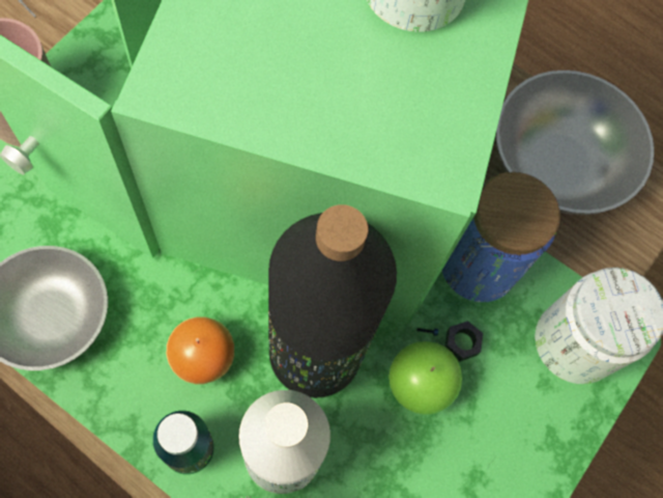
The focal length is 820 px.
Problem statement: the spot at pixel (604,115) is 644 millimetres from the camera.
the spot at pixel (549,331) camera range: 557 millimetres
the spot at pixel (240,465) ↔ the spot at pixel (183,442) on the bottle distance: 78 millimetres
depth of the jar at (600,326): 509 millimetres
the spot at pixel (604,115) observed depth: 644 millimetres
